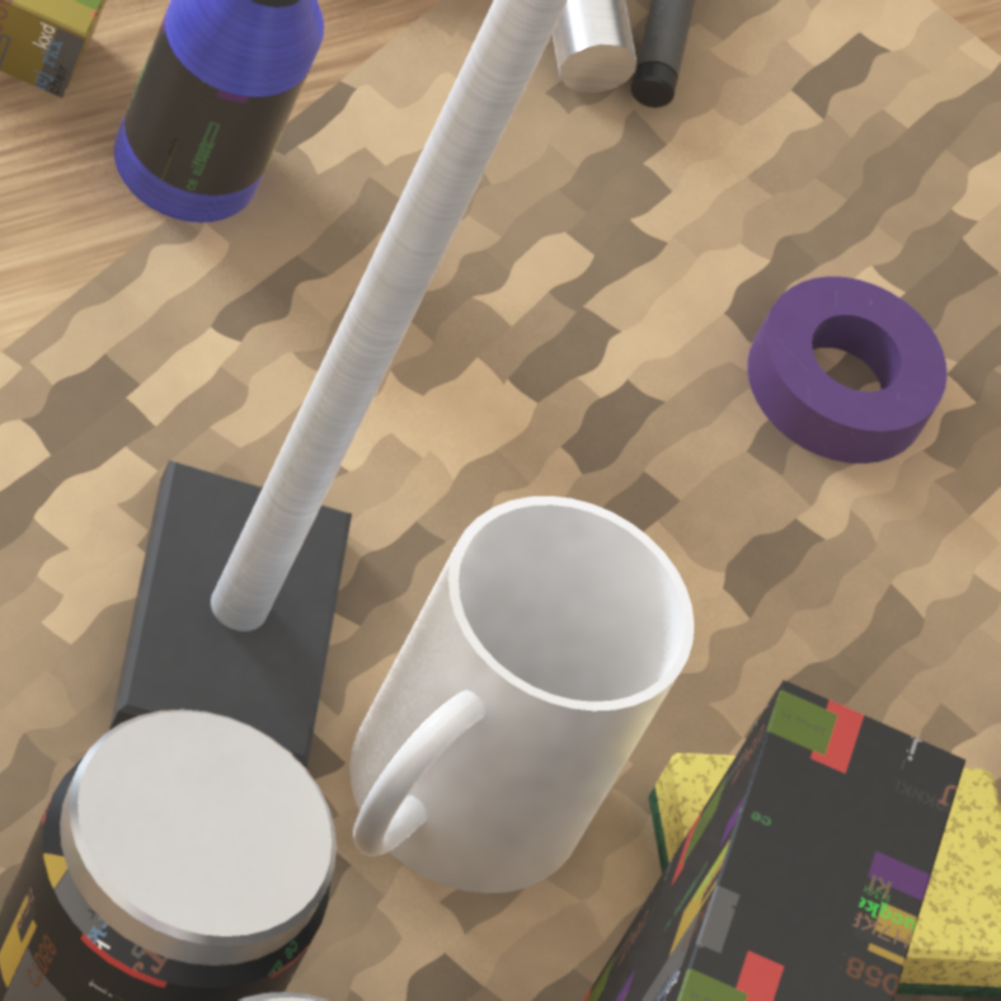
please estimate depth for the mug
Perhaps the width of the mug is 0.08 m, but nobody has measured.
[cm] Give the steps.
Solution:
Actual size ≈ 7.6 cm
Endpoints: (407, 640), (627, 756)
Size in the image = √((627 − 407)² + (756 − 640)²) = 249 px
Focal length ≈ 5890 px
Distance from the camera = focal length × actual size ÷ size in the image = 5890 × 7.6 ÷ 249 = 179.8 cm
